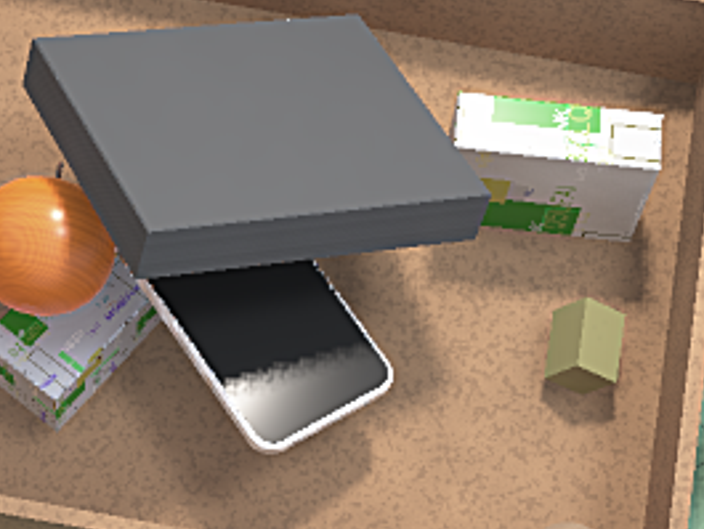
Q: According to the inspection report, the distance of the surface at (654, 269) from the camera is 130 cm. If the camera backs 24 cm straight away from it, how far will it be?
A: 154 cm
